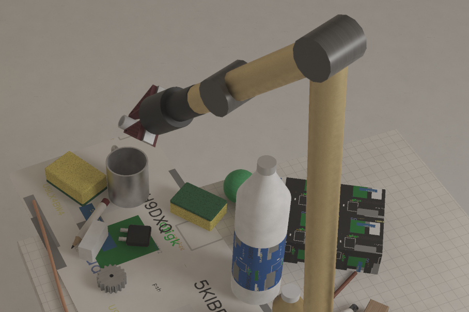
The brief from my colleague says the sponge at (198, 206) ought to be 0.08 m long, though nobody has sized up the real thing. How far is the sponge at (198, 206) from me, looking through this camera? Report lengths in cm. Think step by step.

Actual size ~ 9.9 cm
Edge pixels: (175, 195), (221, 217)
Size in the image = sqrt((221 - 175)**2 + (217 - 195)**2) = 51 px
Focal length ~ 950 px
Distance = focal length * actual size / size in the image = 950 * 9.9 / 51 = 184.4 cm
